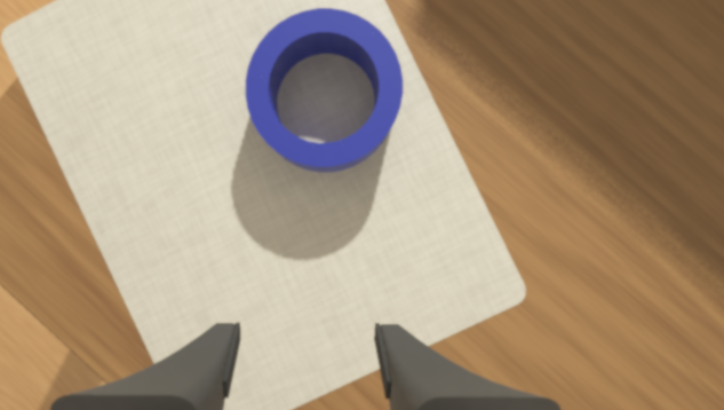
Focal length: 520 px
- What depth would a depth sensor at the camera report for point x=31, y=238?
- 39.1 cm
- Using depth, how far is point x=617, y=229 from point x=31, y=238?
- 45.8 cm
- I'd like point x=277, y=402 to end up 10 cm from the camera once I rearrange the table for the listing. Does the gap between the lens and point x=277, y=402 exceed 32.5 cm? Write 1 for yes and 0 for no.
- 1
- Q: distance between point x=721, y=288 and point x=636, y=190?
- 9.5 cm
